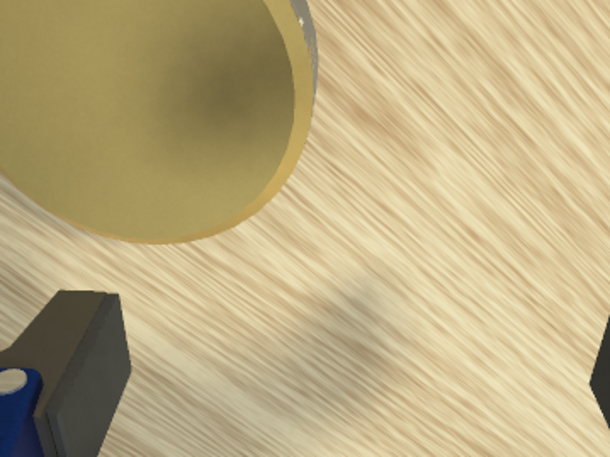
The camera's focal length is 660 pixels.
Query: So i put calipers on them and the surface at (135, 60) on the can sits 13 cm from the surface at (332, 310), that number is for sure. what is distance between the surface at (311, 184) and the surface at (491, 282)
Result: Straight line: 8.2 cm.
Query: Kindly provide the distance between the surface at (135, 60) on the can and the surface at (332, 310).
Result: No need to estimate: it's 13 cm.
